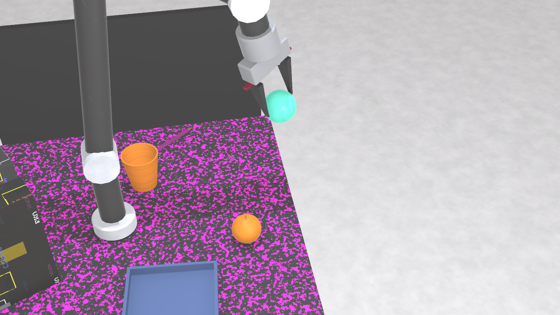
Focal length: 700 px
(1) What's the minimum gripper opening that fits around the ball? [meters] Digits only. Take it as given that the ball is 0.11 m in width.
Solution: 0.11
